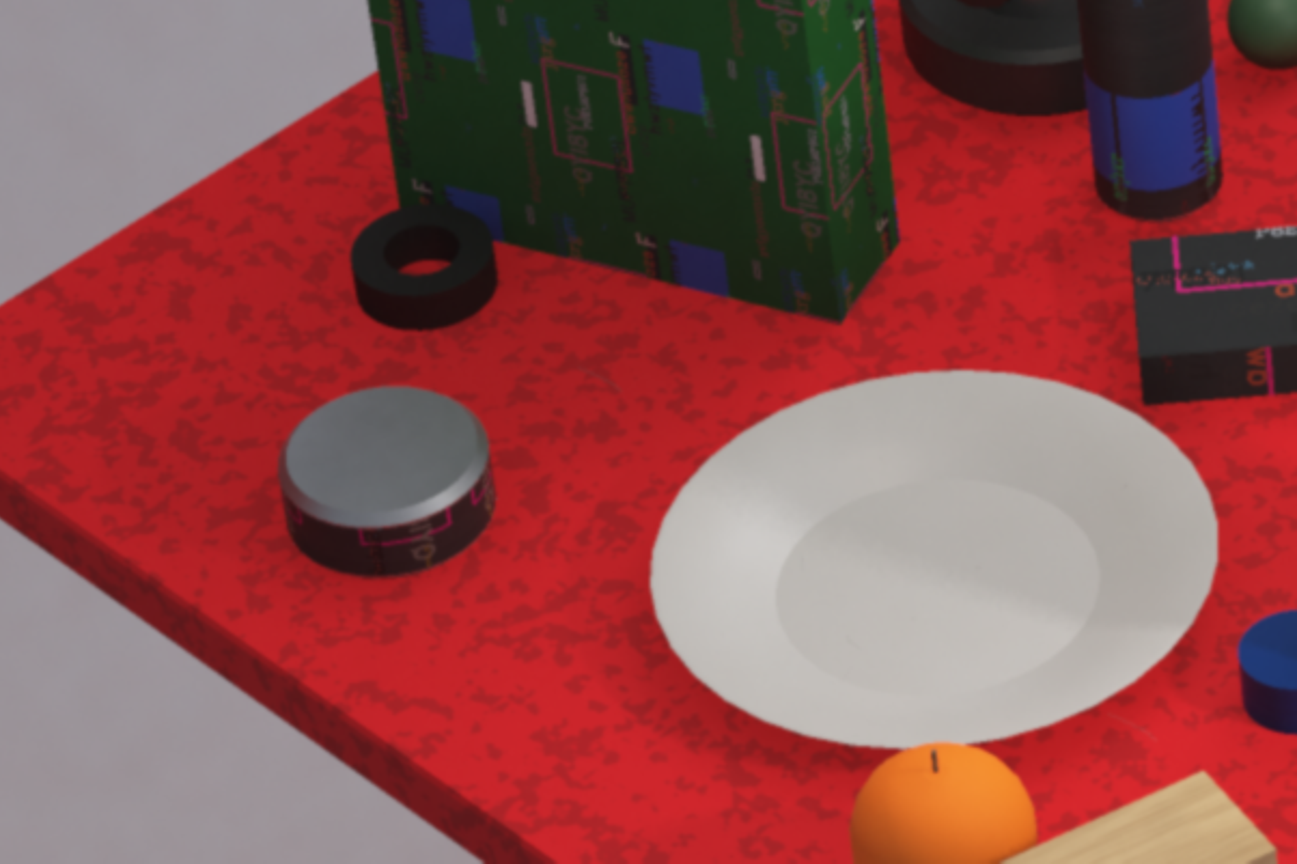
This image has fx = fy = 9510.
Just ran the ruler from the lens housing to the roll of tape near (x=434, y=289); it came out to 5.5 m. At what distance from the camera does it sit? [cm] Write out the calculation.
Depth = 550.0 cm, as given
Answer: 550.0 cm
